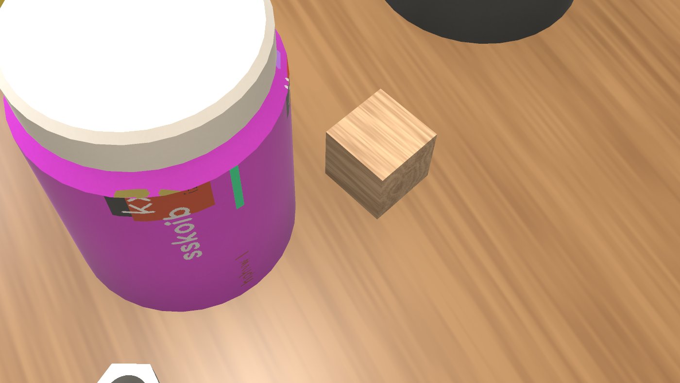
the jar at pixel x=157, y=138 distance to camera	17.1 cm
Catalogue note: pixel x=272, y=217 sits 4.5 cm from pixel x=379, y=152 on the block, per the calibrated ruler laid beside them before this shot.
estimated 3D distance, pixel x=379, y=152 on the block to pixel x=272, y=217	4.5 cm
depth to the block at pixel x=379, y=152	25.2 cm
